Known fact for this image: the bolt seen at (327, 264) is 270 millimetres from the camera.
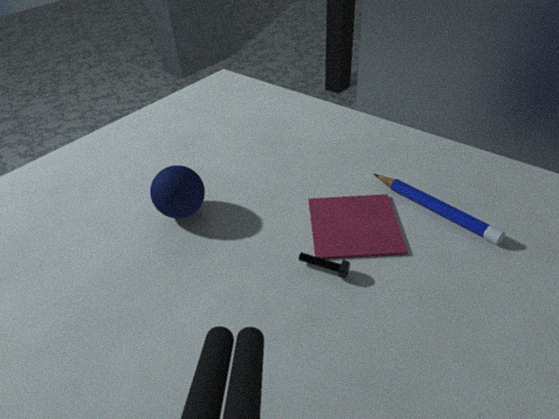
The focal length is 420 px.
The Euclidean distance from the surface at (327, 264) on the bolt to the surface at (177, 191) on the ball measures 117 millimetres.
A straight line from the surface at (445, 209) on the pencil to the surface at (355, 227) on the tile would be 67 millimetres long.
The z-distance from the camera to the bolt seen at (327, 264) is 270 millimetres.
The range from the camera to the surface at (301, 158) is 376 millimetres.
